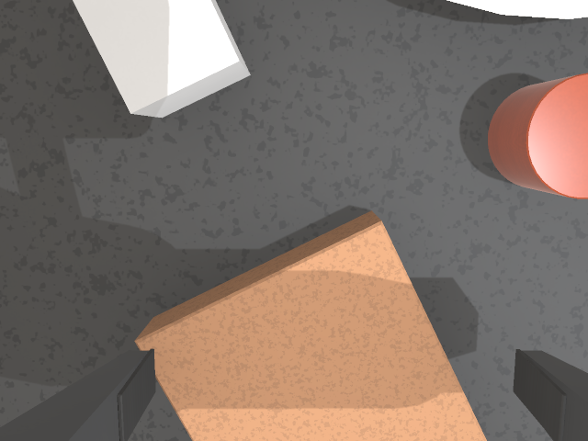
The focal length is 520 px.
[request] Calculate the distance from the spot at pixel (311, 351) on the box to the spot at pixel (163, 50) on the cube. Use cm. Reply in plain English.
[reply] Looks like 9.4 cm.
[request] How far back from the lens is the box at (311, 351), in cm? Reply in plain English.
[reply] It's roughly 15.7 cm from the lens.
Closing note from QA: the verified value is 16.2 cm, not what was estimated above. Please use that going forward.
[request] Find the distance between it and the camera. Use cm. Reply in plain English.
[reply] The depth is 16.2 cm.
